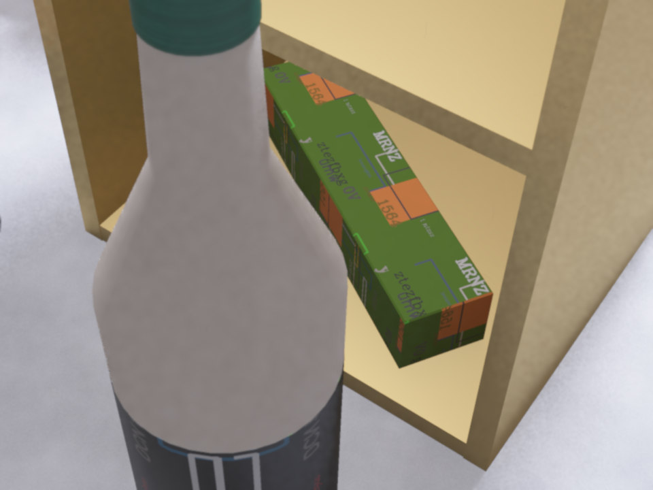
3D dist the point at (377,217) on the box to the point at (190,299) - 9.7 inches.
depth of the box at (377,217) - 20.8 inches.
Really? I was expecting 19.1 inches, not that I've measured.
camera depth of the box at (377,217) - 20.8 inches.
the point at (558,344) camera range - 19.8 inches.
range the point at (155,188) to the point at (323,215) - 11 inches.
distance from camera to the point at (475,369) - 20.4 inches.
